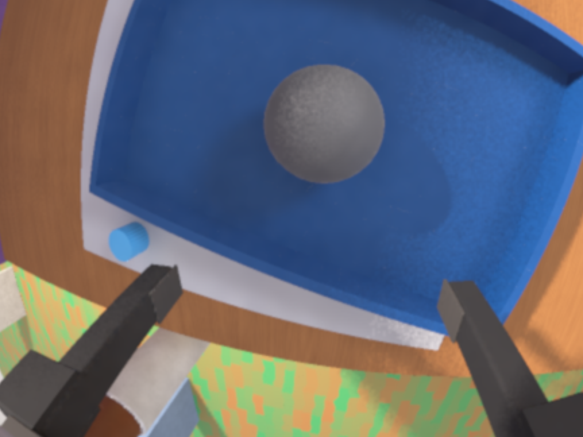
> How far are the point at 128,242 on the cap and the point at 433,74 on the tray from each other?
About 25.2 cm
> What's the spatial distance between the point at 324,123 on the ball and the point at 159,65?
About 16.1 cm
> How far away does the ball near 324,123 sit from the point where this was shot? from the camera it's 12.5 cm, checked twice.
12.5 cm
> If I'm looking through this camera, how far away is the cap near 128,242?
About 21.8 cm
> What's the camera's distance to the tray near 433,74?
About 16 cm
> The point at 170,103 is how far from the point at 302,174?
About 12.7 cm
